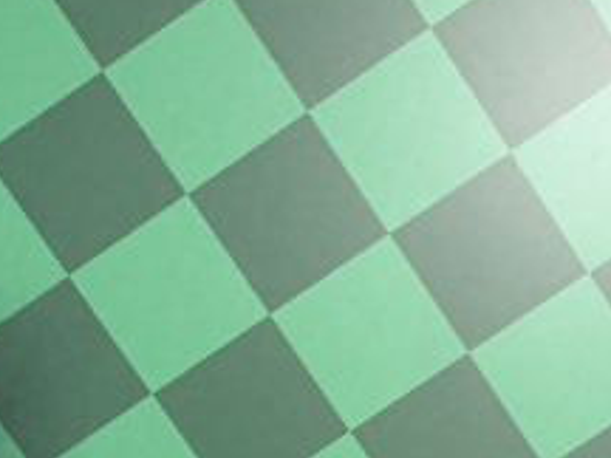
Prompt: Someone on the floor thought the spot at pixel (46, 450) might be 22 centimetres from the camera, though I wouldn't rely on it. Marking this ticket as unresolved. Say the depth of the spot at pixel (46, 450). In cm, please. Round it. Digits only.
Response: 19

